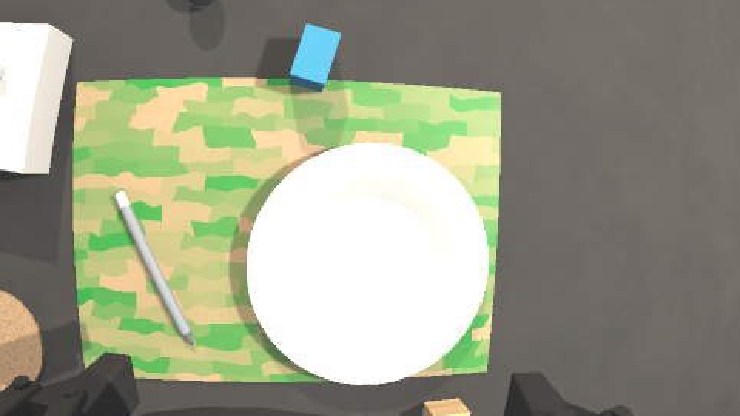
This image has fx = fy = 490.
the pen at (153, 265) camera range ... 31.6 centimetres
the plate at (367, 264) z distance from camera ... 34.6 centimetres
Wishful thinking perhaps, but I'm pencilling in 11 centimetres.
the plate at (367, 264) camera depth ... 34.6 centimetres
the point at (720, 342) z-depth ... 42.7 centimetres
